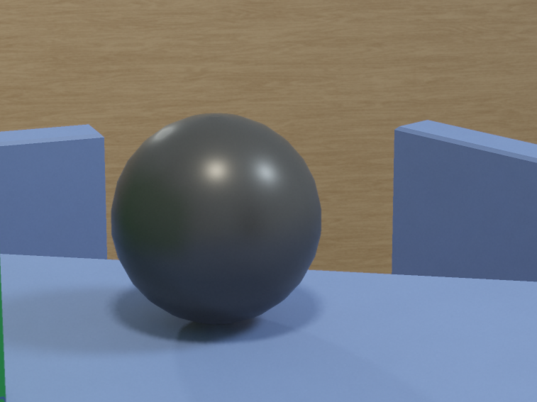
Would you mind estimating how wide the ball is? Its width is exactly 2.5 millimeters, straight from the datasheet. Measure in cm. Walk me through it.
2.5 millimeters can't be right, so I'll go by the picture.
Depth ~ 39.7 cm
Endpoints: (111, 219), (320, 219)
Size in the image = 320 - 111 = 209 px
Focal length ~ 1990 px
Physical size = depth * size in the image / focal length = 39.7 * 209 / 1990 = 4.2 cm
